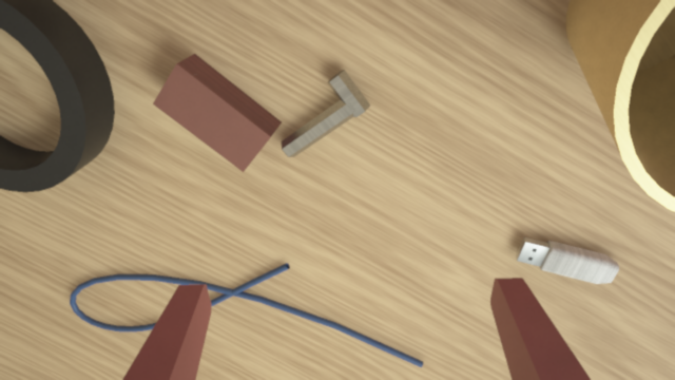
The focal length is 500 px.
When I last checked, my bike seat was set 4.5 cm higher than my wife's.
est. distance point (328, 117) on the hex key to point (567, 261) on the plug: 13.4 cm
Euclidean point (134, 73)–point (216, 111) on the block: 5.3 cm
